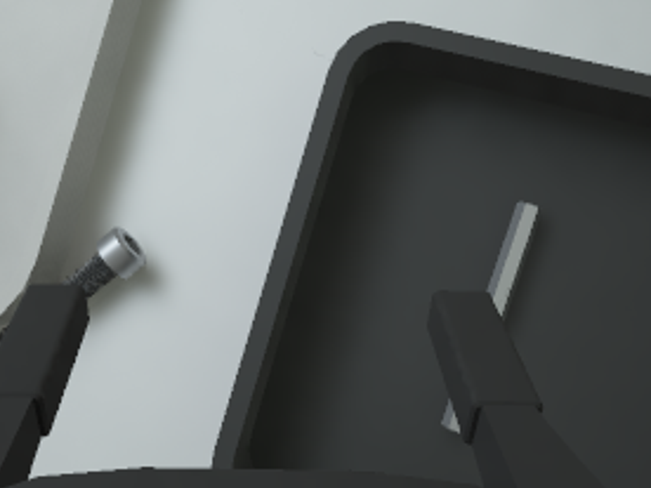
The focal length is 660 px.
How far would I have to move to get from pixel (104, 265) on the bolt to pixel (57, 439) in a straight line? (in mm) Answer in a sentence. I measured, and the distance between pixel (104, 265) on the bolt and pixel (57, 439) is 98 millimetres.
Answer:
The stated value is 98 millimetres.
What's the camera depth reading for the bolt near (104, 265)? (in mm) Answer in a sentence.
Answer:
It's 321 millimetres away.
